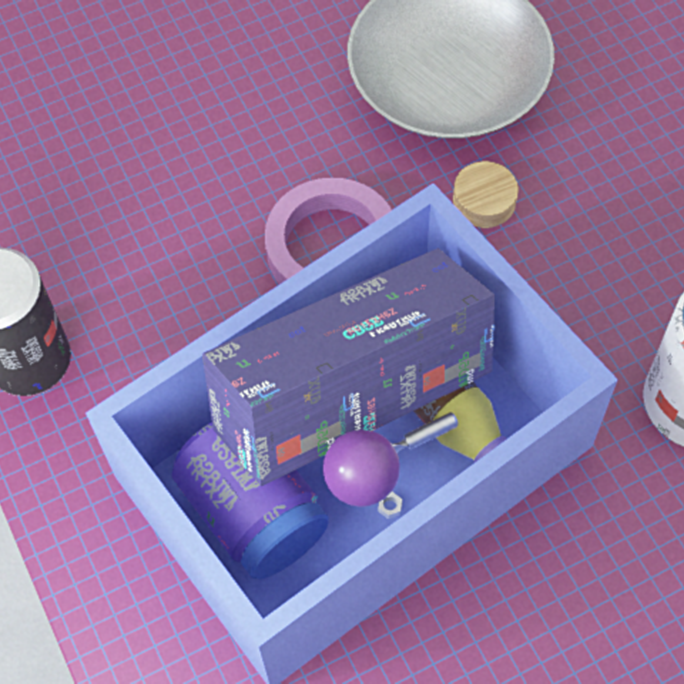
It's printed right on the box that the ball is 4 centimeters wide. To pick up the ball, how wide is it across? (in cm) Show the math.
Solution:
Actual size ≈ 4.0 cm, as given
Answer: 4.0 cm
